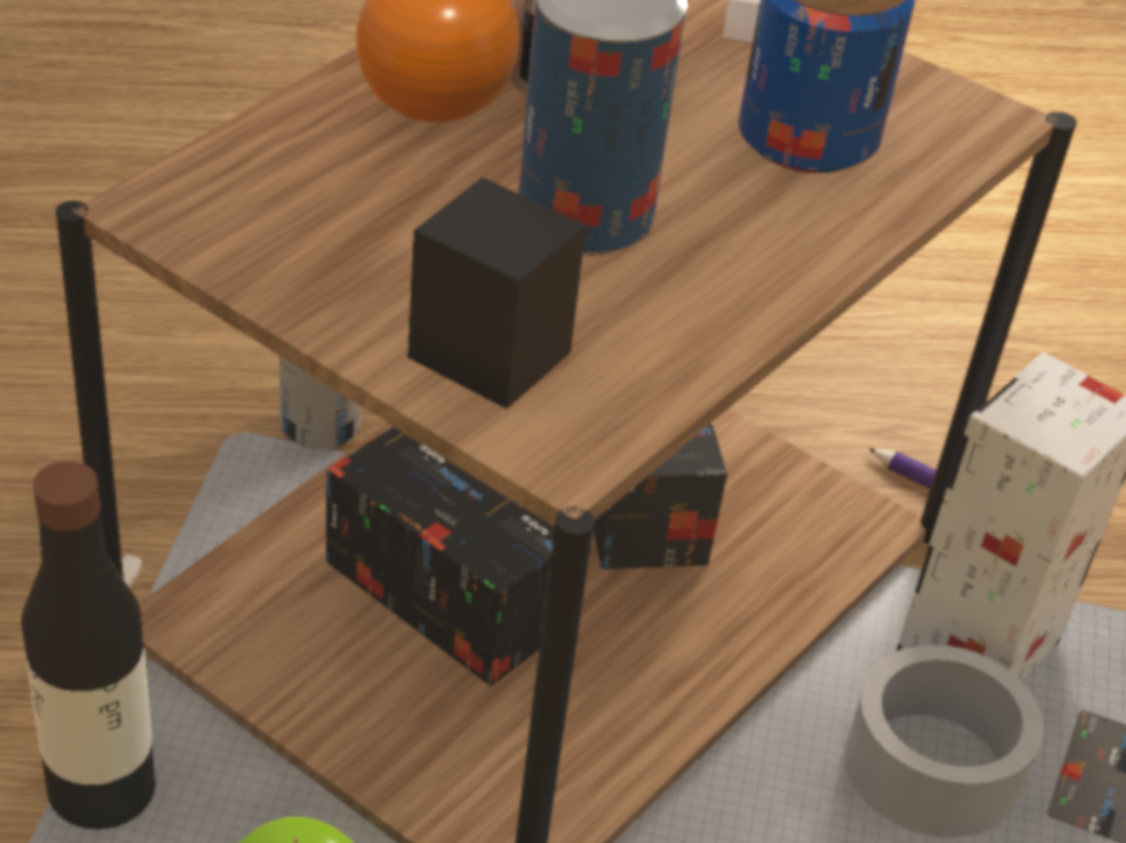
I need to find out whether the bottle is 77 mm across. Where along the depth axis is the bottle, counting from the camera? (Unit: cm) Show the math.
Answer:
True size ≈ 5.7 cm
Opposite edges: (27, 653), (141, 636)
Apparent size = sqrt((141 - 27)^2 + (653 - 636)^2) = 115 px
Focal length ≈ 2020 px
Depth = focal length * true size / apparent size = 2020 * 5.7 / 115 = 100.1 cm
